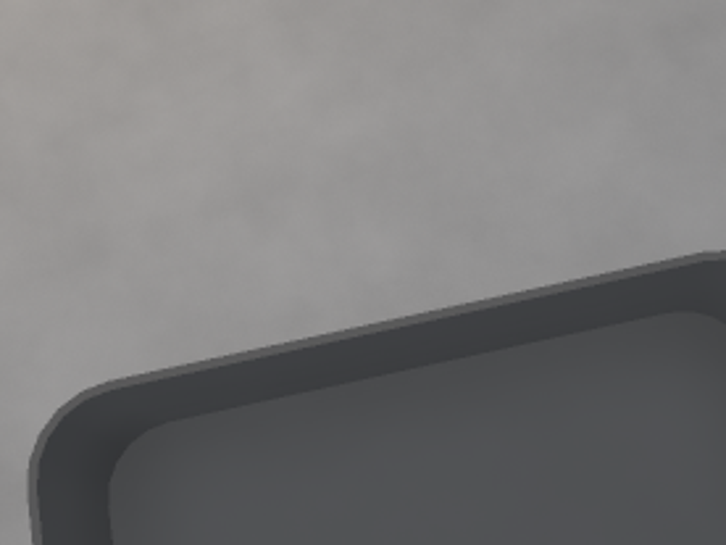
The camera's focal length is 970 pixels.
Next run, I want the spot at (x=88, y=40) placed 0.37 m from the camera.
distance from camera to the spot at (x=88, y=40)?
0.485 m.
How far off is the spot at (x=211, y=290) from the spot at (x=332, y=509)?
0.112 m.
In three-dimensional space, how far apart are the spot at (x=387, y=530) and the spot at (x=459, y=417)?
0.055 m.
